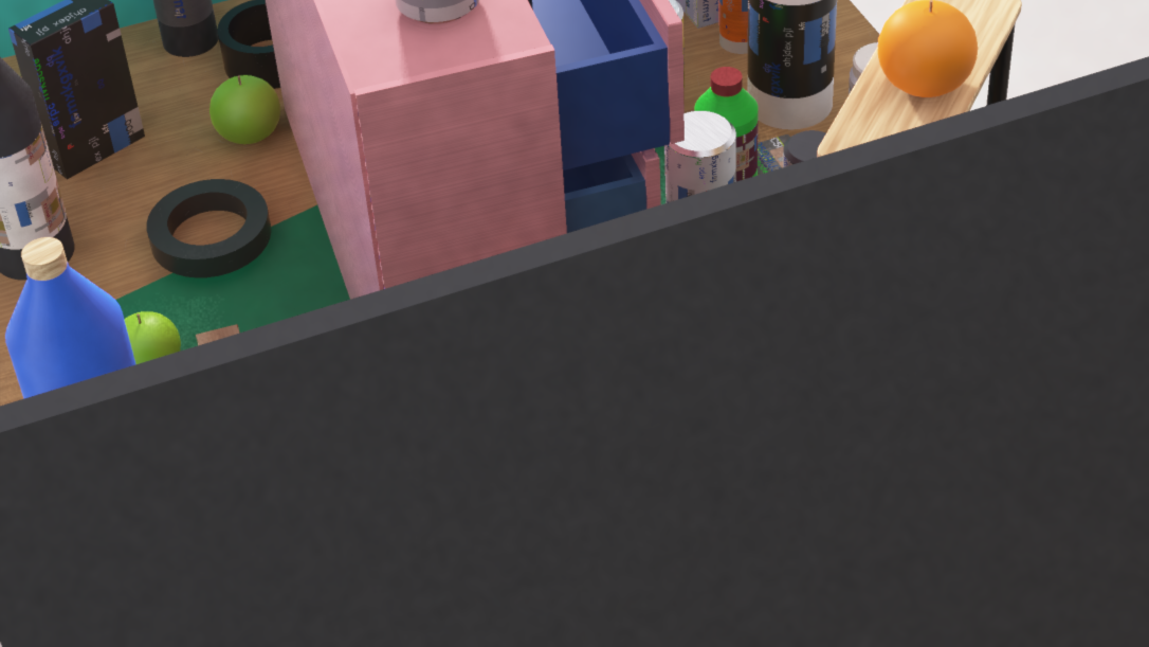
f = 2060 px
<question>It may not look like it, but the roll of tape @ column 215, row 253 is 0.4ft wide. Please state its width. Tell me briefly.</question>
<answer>Using the given value, 0.4ft.</answer>
